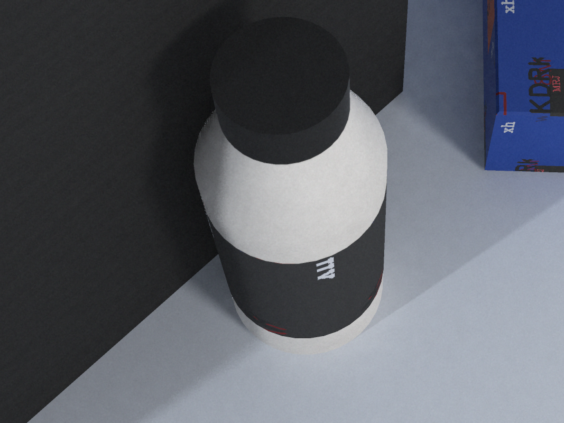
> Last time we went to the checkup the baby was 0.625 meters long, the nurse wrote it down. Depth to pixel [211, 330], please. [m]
0.329
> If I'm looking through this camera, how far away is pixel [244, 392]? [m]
0.319
